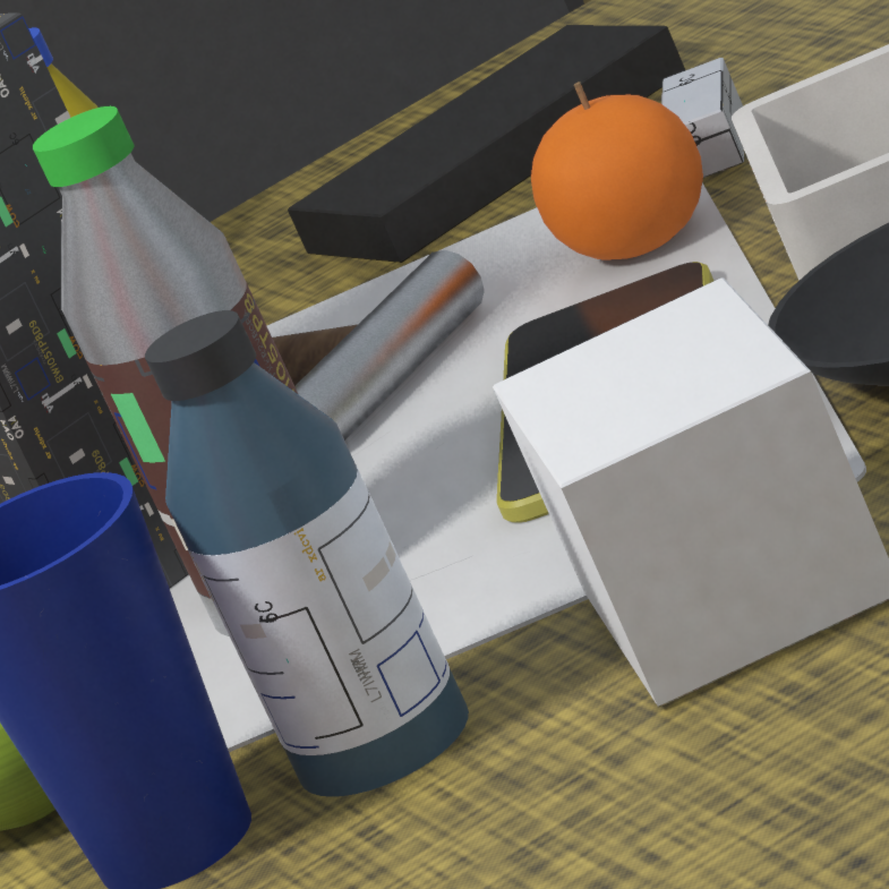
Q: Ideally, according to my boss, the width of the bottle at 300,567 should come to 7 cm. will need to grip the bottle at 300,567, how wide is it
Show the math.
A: Distance from the camera ≈ 125.1 cm
Endpoints: (207, 590), (376, 511)
Size in the image = √((376 − 207)² + (590 − 511)²) = 187 px
Focal length ≈ 4250 px
Actual size = distance from the camera × size in the image ÷ focal length = 125.1 × 187 ÷ 4250 = 5.5 cm
